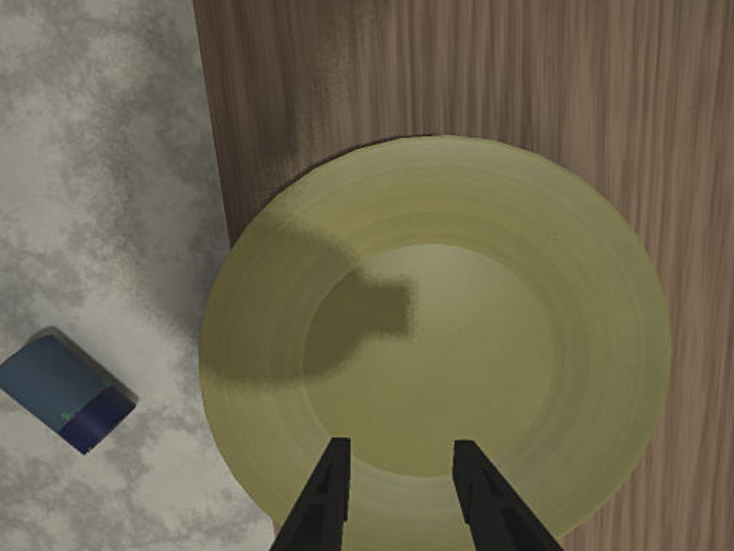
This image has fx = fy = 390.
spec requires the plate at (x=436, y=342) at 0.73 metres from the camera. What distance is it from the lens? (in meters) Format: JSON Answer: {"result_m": 0.22}
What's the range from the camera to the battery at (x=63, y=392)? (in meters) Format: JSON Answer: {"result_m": 0.2}
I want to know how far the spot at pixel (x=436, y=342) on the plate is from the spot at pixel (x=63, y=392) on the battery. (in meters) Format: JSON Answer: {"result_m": 0.2}
